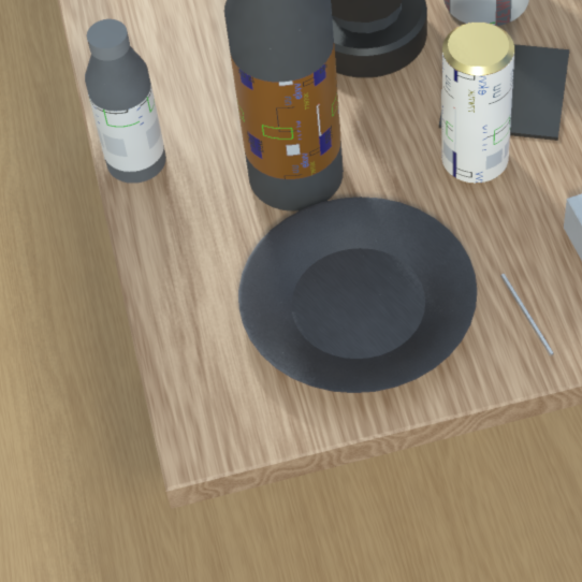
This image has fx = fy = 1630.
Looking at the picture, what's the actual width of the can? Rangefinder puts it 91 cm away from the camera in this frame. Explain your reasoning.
Distance = 91.0 cm (from the question)
Endpoints: (442, 103), (511, 103)
Size in the image = 511 - 442 = 69 px
Real size = distance * size in the image / focal length = 91.0 * 69 / 1630 = 3.9 cm
